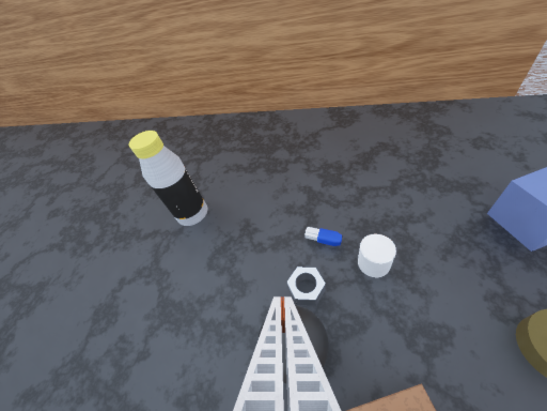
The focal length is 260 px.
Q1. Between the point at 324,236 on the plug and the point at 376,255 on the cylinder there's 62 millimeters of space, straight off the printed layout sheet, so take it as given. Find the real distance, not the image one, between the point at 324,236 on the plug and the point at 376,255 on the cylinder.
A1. 62 millimeters

